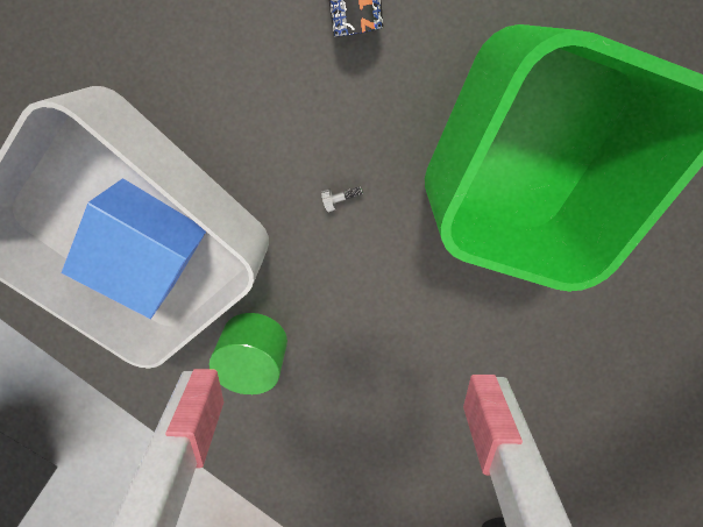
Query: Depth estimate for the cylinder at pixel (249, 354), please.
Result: Roughly 30.4 cm.
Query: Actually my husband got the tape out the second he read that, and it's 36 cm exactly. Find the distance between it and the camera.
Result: The camera is 36 cm from the cylinder at pixel (249, 354).
